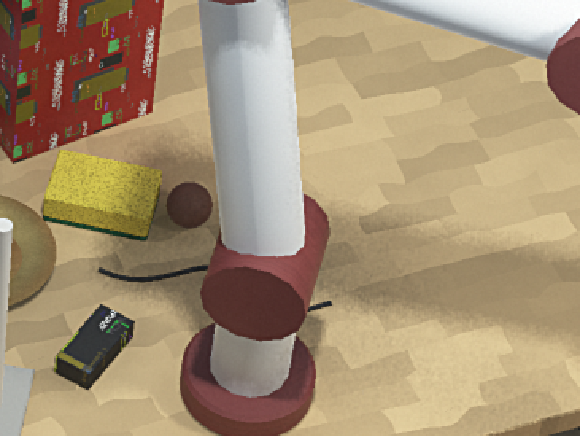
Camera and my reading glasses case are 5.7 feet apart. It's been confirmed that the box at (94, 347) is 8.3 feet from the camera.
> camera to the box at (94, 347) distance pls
8.3 feet
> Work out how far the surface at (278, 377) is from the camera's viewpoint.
8.2 feet
